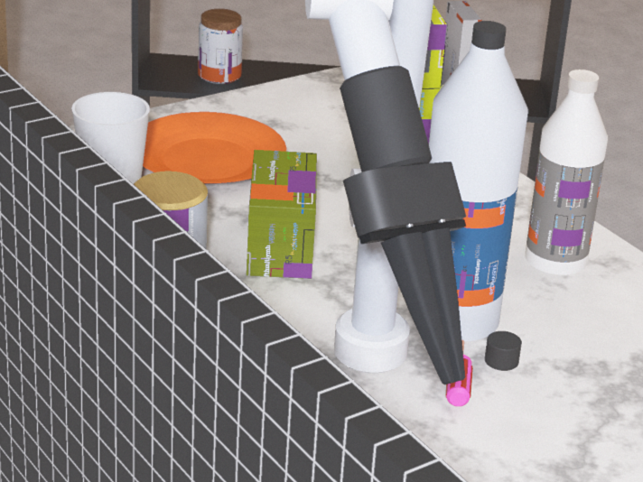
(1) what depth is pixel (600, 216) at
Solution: 325.3 centimeters
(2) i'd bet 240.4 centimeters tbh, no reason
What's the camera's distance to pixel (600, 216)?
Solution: 325.3 centimeters
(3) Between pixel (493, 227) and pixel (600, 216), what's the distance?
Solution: 183.9 centimeters
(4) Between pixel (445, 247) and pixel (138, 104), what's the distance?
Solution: 66.4 centimeters
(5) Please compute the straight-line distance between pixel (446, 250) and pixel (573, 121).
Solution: 50.6 centimeters
